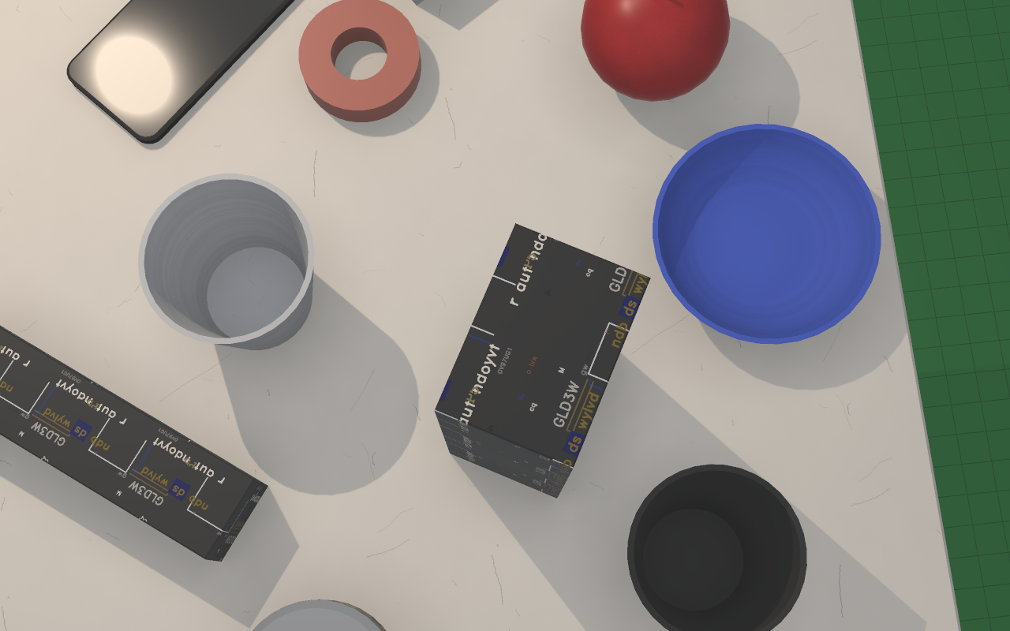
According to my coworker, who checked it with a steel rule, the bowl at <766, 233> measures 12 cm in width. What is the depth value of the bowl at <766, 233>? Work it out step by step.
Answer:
Physical size = 12.0 cm (given)
Opposite edges: (652, 233), (880, 233)
Size in the image = 880 − 652 = 228 px
Focal length ≈ 1320 px
Depth = focal length × physical size / size in the image = 1320 × 12.0 / 228 = 69.5 cm
